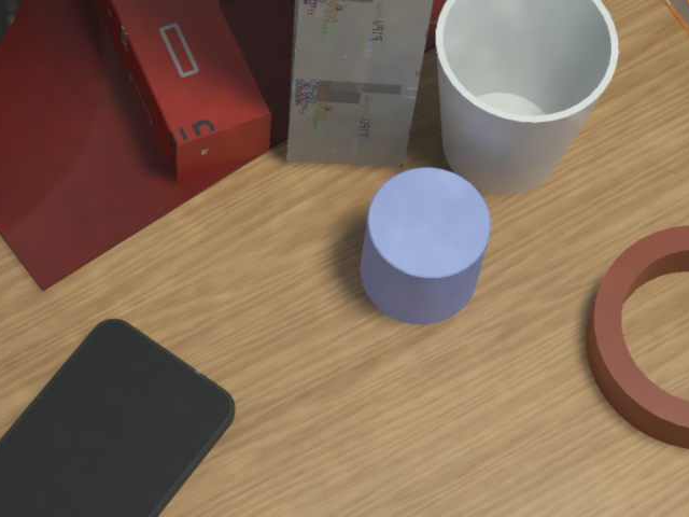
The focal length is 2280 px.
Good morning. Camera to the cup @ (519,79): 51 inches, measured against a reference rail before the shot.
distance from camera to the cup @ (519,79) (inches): 51
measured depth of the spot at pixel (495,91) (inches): 51.4
